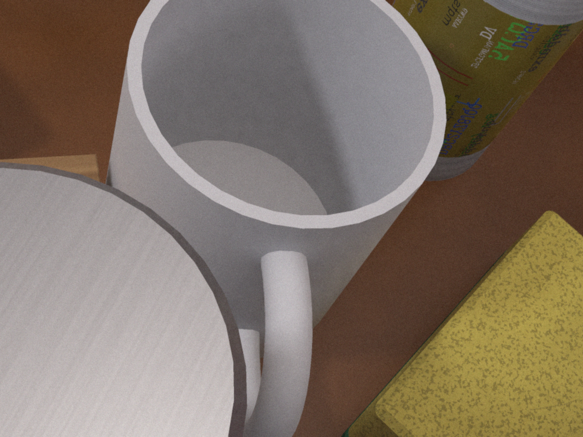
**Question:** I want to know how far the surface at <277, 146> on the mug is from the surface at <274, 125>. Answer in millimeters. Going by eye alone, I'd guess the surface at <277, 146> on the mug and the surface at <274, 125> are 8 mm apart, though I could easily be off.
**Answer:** 10

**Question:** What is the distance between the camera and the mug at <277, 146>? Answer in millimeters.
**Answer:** 293

